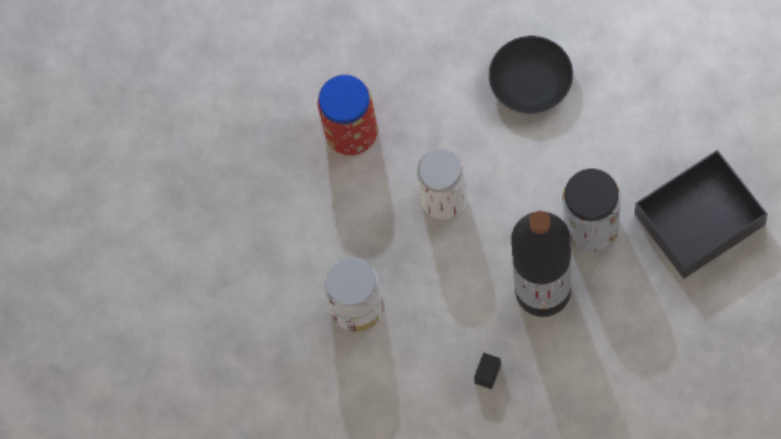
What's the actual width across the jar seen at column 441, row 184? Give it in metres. I'd put it at 0.07 m.
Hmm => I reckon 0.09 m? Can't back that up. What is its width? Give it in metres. It measures about 0.07 m.
